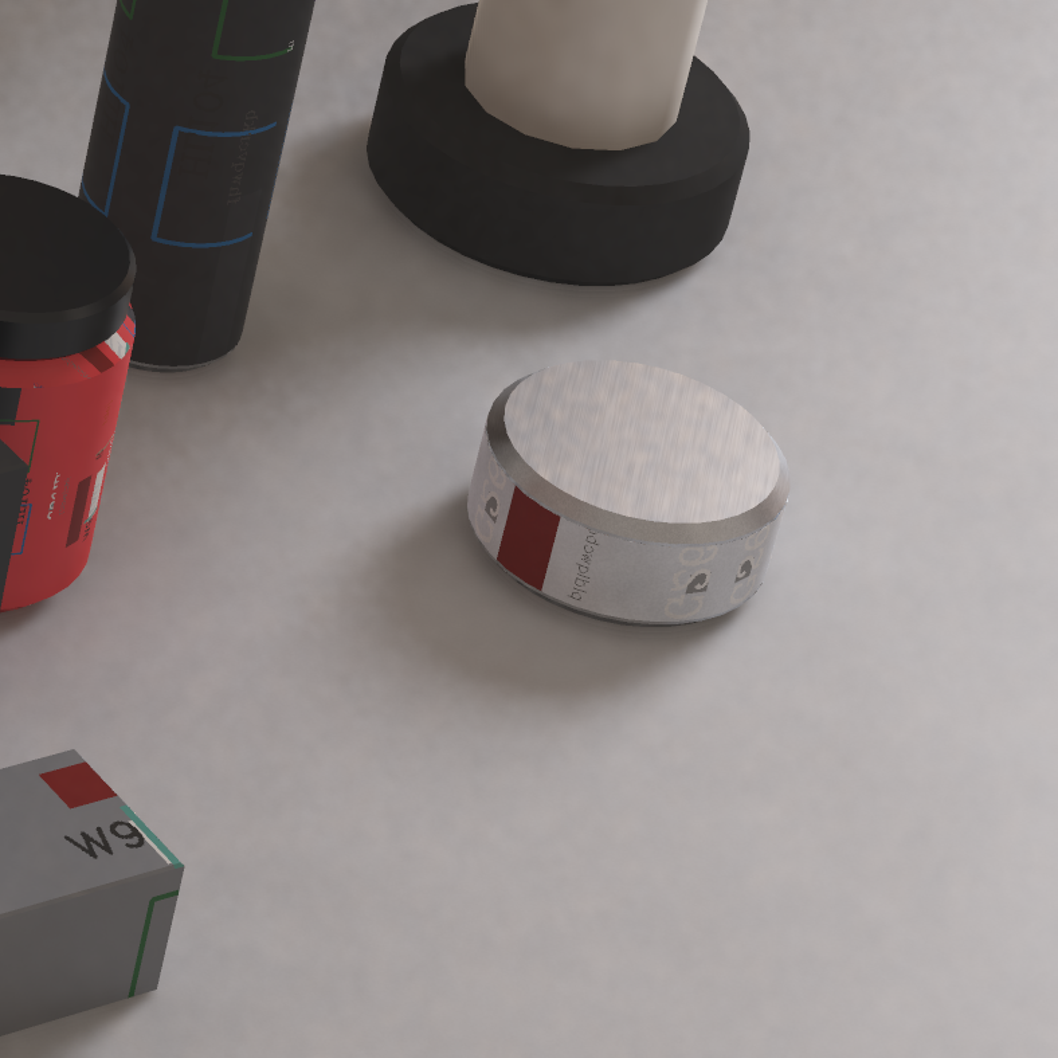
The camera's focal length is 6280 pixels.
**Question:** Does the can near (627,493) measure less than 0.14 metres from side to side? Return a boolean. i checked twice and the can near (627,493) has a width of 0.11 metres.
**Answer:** true

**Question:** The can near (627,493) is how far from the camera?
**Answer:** 2.21 metres

